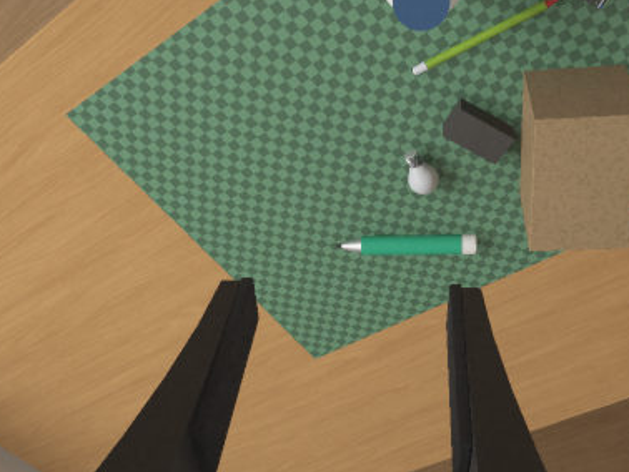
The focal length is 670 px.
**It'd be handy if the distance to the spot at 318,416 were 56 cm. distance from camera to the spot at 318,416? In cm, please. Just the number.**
80.7

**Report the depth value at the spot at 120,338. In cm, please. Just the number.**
77.1

